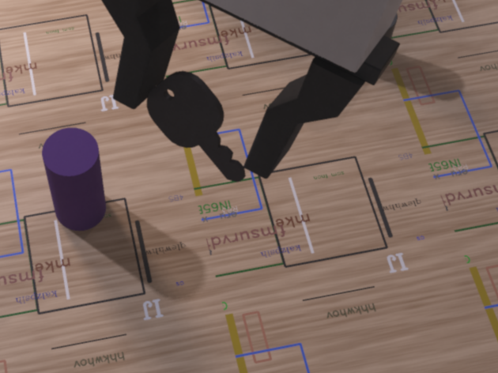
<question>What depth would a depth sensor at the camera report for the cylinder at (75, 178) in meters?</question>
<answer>0.626 m</answer>
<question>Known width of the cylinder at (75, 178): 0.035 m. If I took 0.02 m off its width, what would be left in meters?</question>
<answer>0.015 m</answer>
